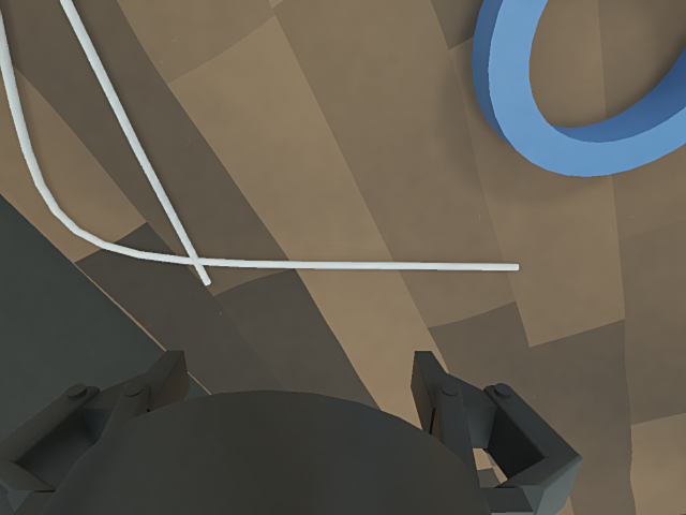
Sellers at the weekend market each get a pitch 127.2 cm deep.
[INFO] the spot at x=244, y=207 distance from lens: 20.5 cm
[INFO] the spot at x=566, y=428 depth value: 31.4 cm
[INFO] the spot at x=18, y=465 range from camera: 8.1 cm
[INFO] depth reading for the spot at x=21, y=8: 15.6 cm
